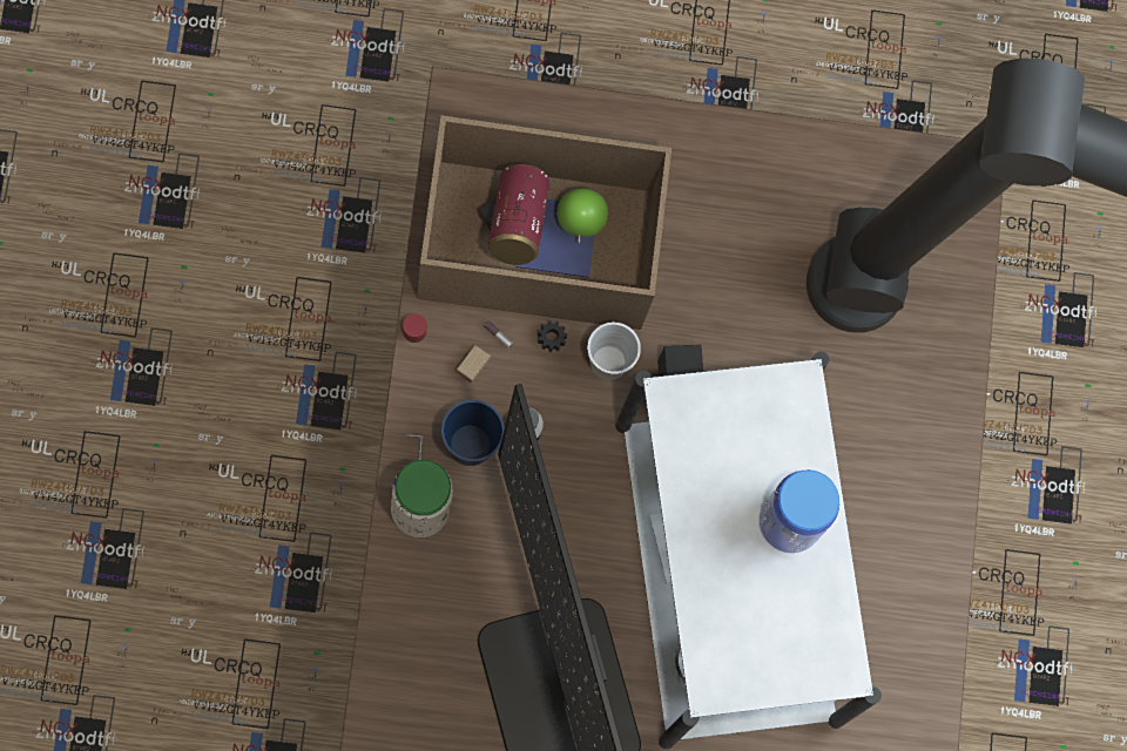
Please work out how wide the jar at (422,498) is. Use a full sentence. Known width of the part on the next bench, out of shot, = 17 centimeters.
The physical width of the jar at (422,498) comes out to 7 centimeters.
